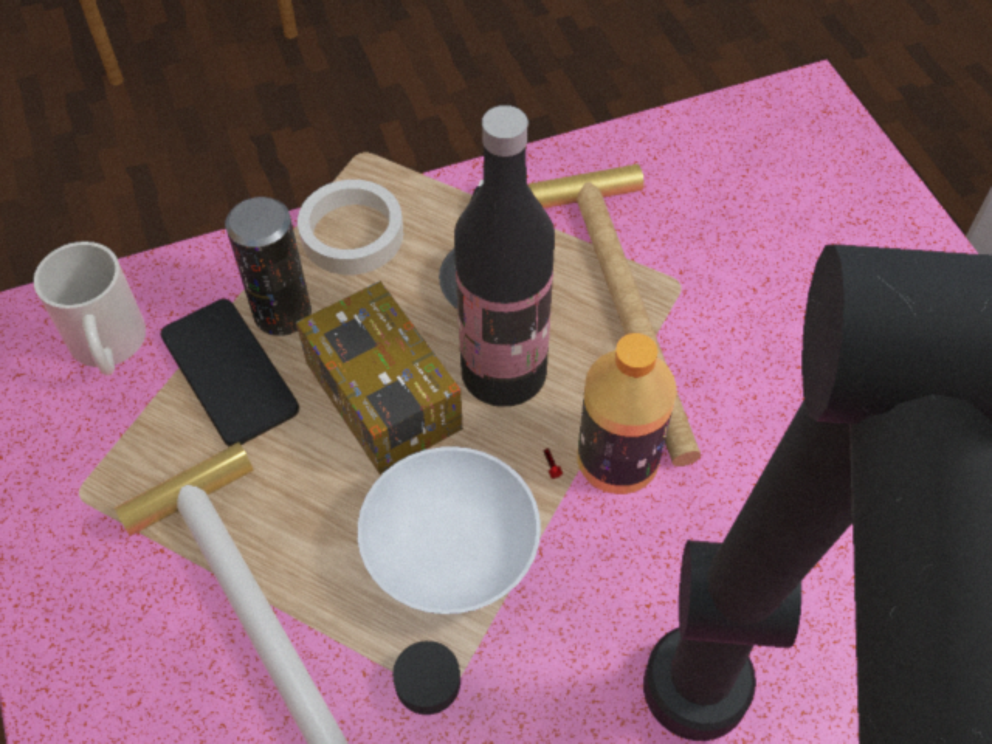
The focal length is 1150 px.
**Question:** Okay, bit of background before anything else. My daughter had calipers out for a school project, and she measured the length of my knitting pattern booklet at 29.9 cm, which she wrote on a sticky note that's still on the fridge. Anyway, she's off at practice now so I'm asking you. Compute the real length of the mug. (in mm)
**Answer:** 111 mm.

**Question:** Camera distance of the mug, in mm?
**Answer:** 969 mm.

